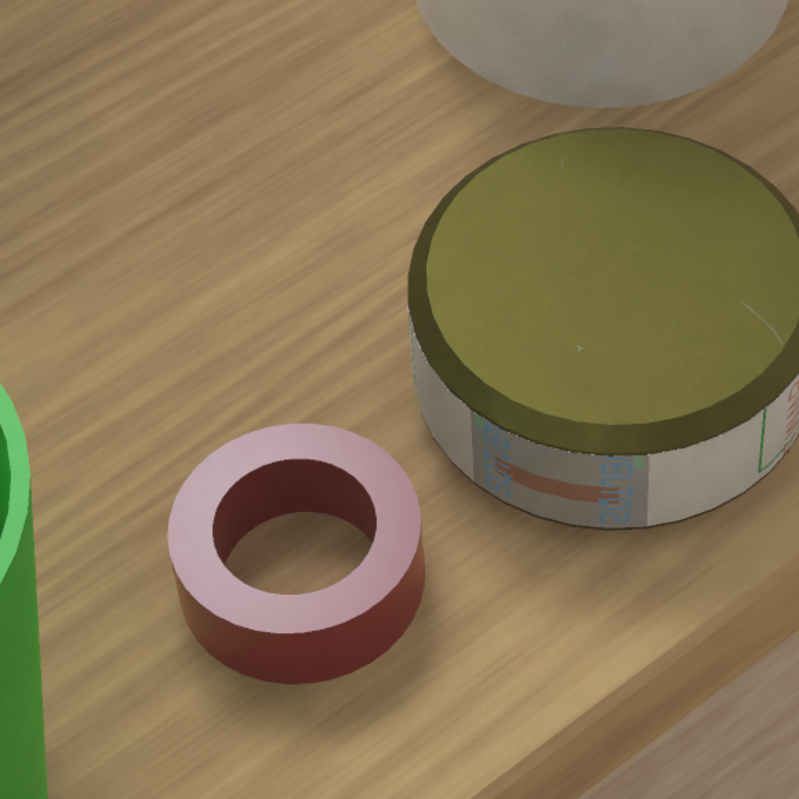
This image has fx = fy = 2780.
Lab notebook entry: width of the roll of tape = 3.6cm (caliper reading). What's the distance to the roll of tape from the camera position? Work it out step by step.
Physical span ≈ 3.6 cm, as given
Opposite edges: (174, 574), (421, 533)
Span in the image = √((421 - 174)² + (574 - 533)²) = 250 px
Distance = focal length × physical span / span in the image = 2780 × 3.6 / 250 = 40.0 cm
